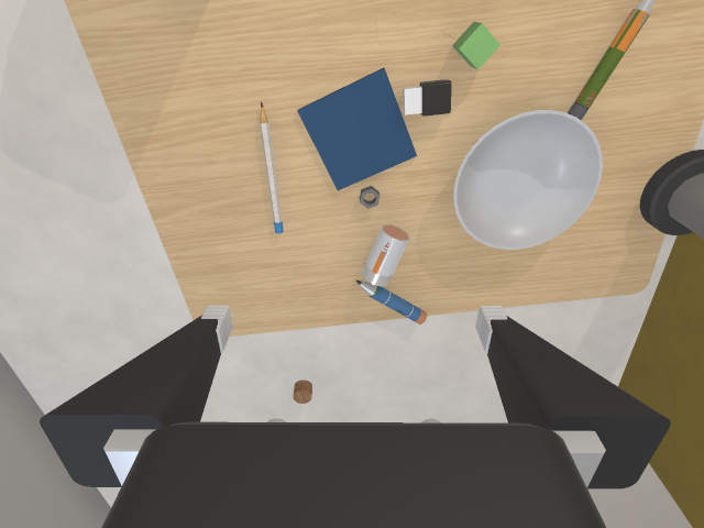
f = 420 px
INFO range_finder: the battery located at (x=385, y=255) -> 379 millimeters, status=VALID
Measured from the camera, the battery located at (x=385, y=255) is 379 millimeters away.
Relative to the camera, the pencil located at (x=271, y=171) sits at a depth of 354 millimeters.
